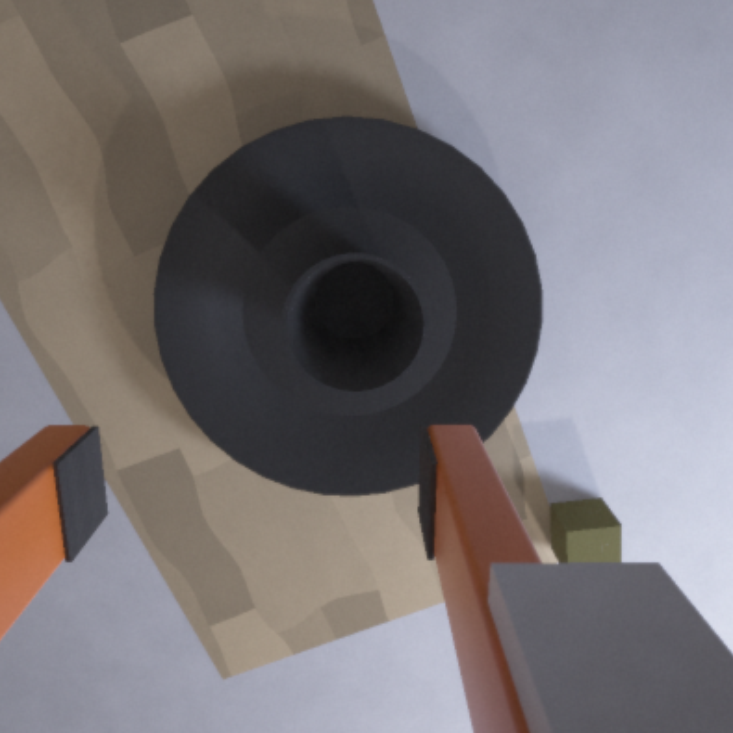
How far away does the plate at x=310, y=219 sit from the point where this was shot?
437 mm from the camera.

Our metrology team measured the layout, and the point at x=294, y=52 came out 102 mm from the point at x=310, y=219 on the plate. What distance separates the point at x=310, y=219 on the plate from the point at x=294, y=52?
It comes to 102 mm.

